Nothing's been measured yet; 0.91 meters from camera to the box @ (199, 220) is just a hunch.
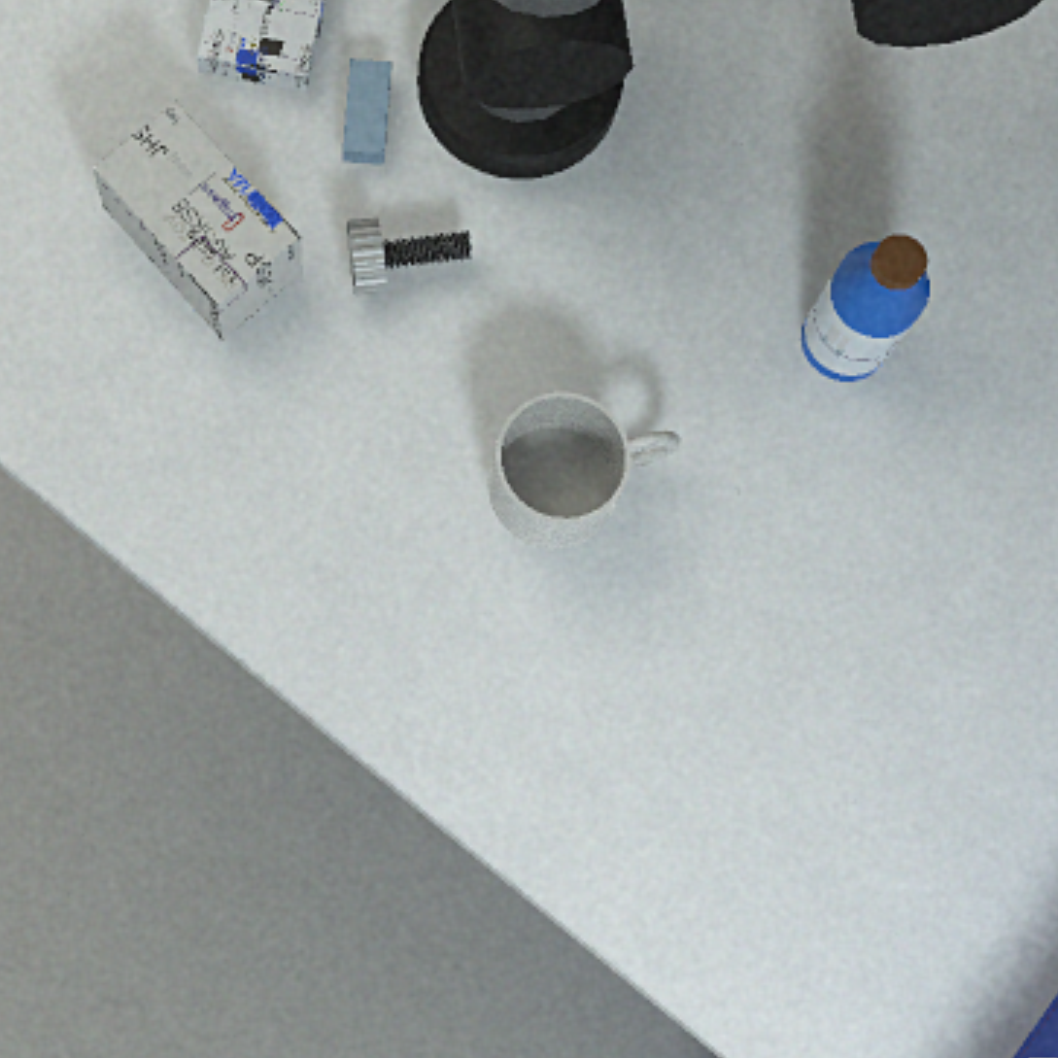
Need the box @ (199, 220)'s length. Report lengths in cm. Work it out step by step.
Depth ≈ 151.2 cm
Opposite edges: (128, 140), (270, 298)
Span in pixels = √((270 − 128)² + (298 − 140)²) = 212 px
Focal length ≈ 2420 px
True span = depth × span in pixels / focal length = 151.2 × 212 / 2420 = 13.2 cm
